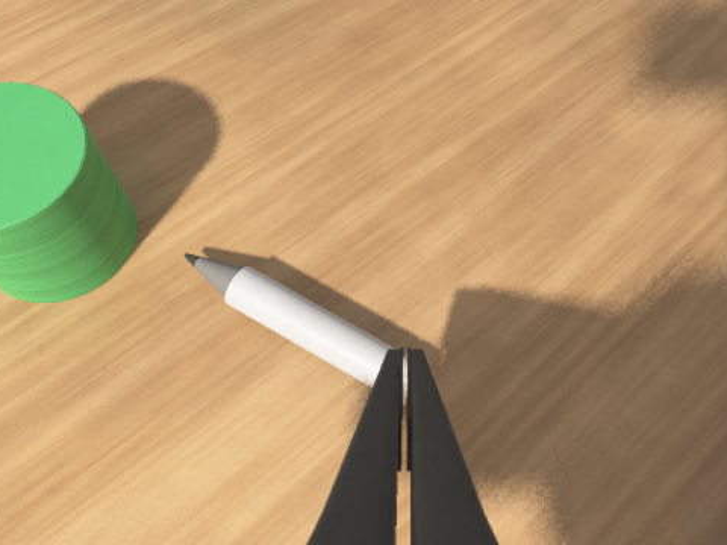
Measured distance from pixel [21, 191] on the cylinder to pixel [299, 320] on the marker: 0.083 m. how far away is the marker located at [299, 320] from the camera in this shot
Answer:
Depth: 0.193 m.
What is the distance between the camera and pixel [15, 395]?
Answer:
The camera is 0.195 m from pixel [15, 395].
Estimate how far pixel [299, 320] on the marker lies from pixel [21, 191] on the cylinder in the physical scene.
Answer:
The answer is 0.083 m.
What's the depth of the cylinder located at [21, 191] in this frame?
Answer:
Depth: 0.171 m.
